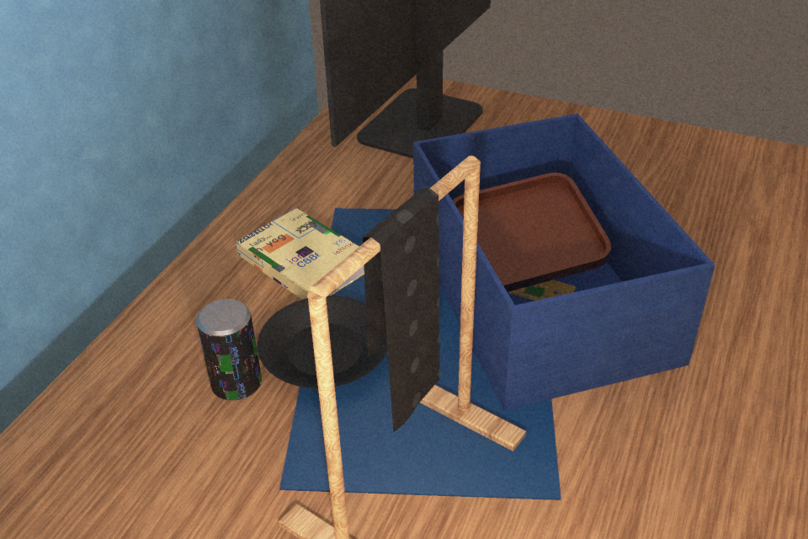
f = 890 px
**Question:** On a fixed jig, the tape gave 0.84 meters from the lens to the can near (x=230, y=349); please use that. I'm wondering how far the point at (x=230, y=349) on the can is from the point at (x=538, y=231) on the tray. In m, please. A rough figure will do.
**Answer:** 0.36

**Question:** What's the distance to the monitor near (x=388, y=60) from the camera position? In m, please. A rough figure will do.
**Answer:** 1.14

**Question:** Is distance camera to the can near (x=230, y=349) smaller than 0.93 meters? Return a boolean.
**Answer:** true

